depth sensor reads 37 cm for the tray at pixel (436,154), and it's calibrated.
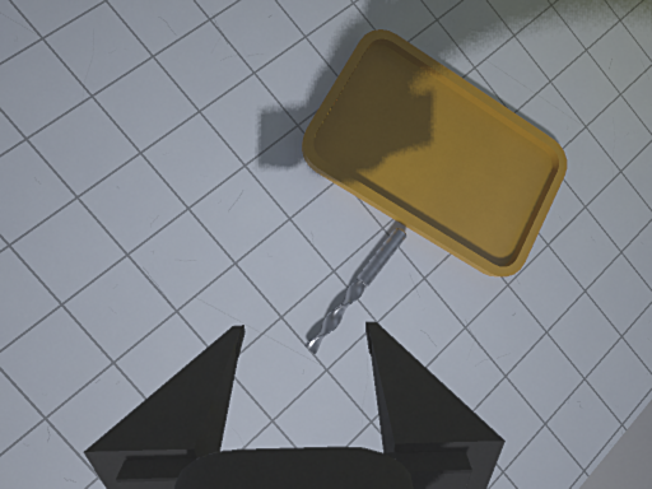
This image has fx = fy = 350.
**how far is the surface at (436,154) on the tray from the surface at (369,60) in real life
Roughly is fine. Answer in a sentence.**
It comes to 12 cm.

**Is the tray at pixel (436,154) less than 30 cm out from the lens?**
no

